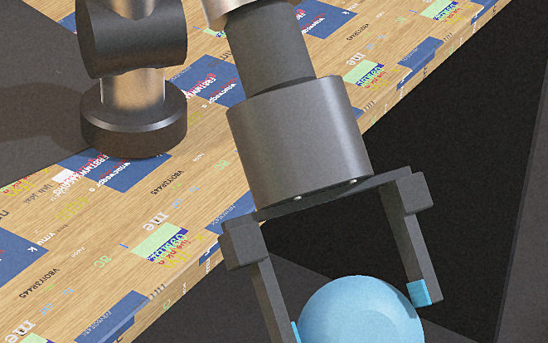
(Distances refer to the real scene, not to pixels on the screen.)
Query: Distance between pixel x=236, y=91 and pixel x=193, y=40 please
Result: 112 mm
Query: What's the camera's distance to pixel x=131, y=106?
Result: 1109 mm
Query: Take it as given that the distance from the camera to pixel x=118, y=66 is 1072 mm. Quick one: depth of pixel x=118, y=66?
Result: 1072 mm
